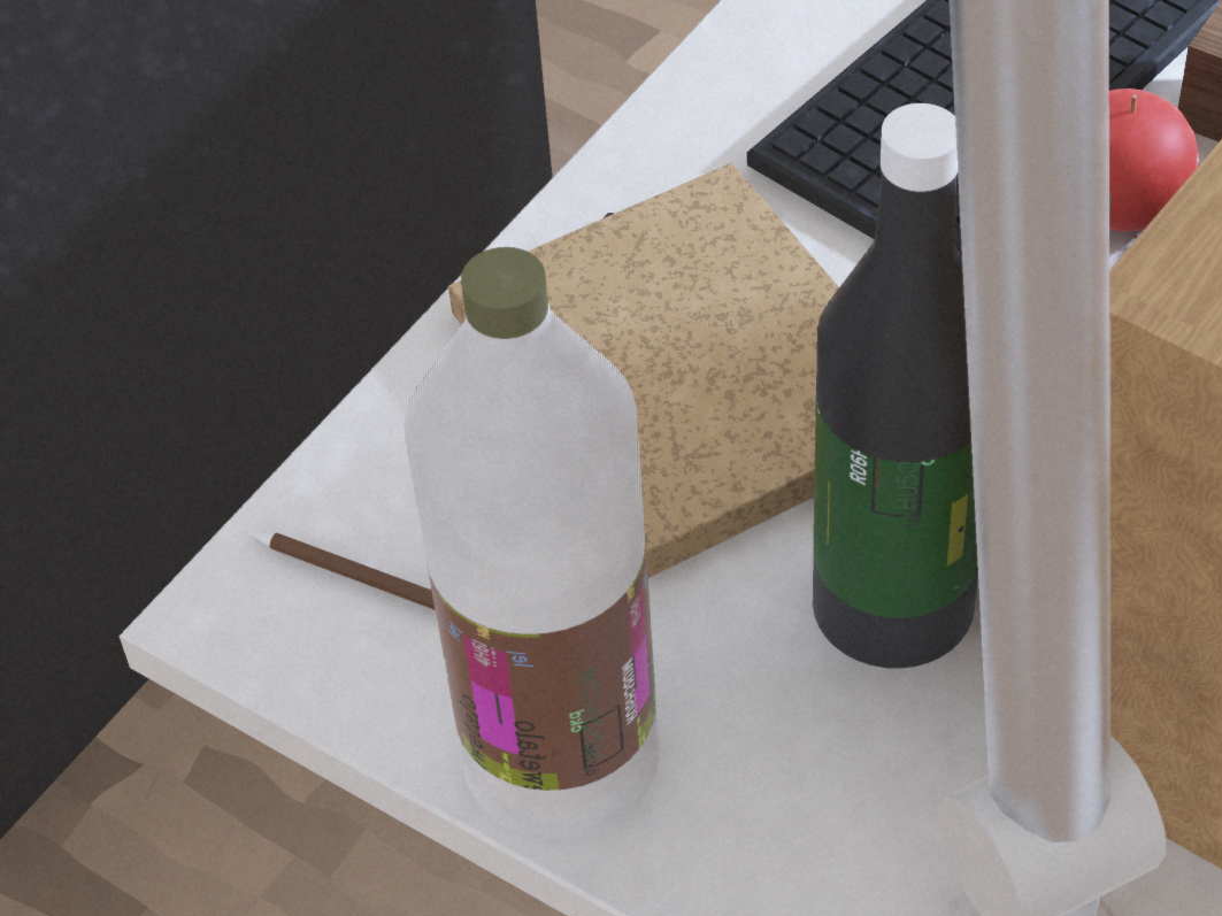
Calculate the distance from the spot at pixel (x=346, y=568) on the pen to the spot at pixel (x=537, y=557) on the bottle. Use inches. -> 10.5
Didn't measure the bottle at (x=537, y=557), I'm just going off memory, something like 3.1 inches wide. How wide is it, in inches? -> 3.4
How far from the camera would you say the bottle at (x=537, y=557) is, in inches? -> 38.1
